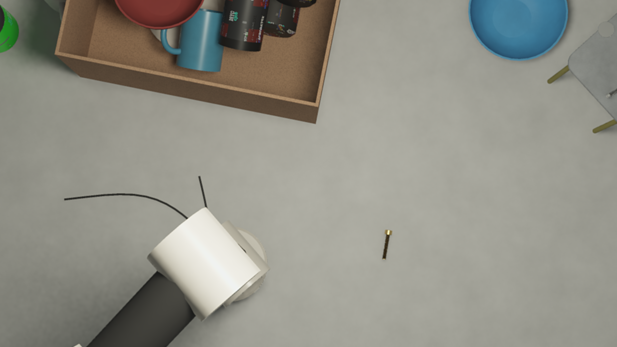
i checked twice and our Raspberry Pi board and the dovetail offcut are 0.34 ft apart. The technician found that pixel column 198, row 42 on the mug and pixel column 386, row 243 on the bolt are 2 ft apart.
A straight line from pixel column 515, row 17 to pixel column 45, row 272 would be 4 ft long.
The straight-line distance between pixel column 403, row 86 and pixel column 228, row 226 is 1.8 ft.
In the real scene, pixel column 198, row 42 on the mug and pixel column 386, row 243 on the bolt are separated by 2 ft, point to point.
